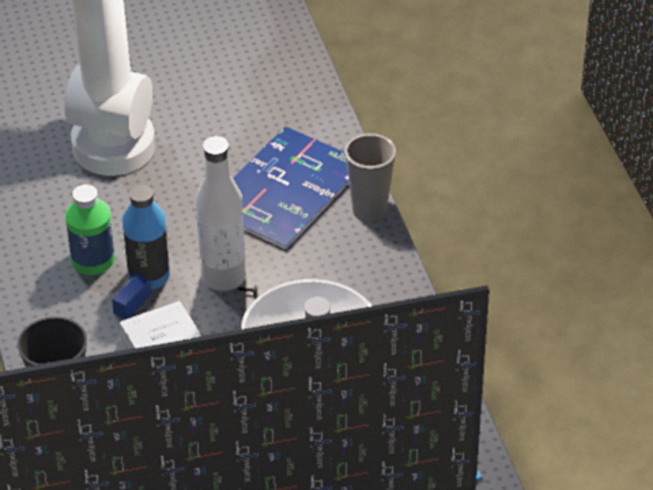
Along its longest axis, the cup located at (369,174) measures 0.12 metres.
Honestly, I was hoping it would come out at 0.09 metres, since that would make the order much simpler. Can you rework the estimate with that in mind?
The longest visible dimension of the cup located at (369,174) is 0.12 metres.
